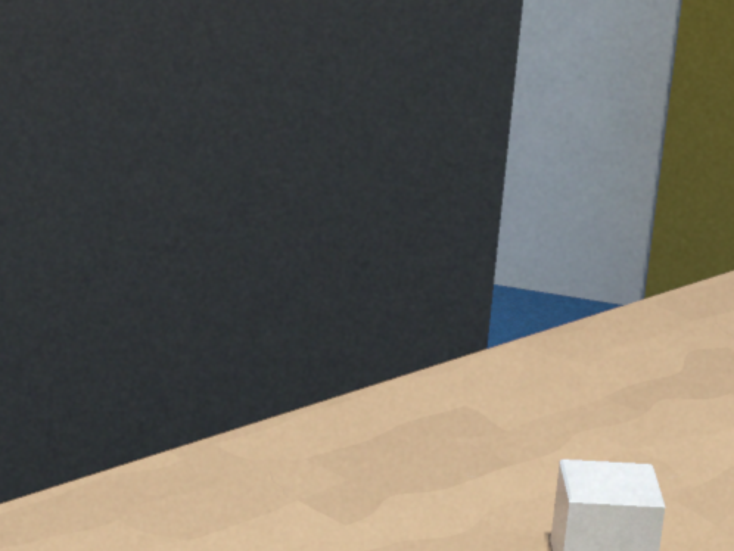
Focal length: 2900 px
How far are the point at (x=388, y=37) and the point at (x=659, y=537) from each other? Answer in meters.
0.71m
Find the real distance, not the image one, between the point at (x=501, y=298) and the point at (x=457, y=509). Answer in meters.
2.75m
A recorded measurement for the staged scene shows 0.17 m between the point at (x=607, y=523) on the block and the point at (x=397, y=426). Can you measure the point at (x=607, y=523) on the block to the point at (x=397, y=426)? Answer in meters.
0.17m
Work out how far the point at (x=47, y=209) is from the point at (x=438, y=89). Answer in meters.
0.31m
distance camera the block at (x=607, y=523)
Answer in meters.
1.18m
